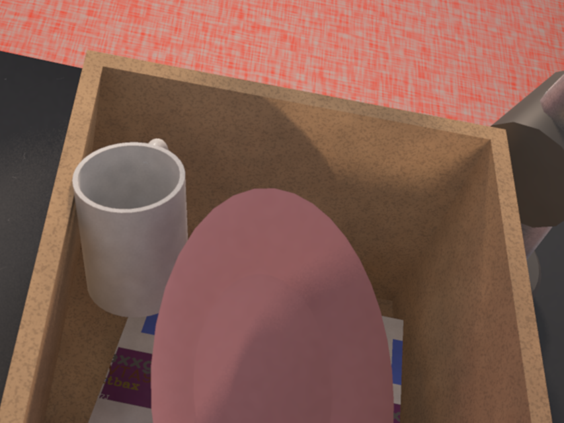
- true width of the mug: 65 mm
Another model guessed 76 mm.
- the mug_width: 65 mm
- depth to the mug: 560 mm
